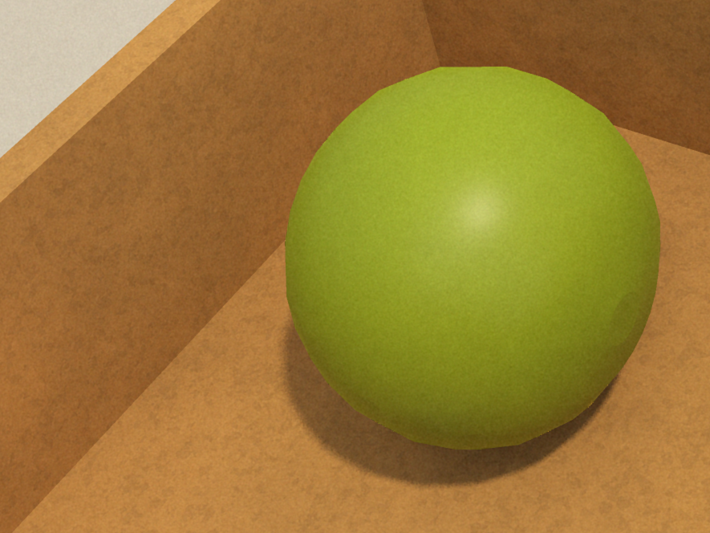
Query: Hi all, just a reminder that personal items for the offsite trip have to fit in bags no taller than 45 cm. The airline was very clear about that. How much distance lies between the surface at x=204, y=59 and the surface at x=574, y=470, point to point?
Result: 12.6 cm
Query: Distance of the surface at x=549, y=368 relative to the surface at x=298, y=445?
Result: 8.1 cm
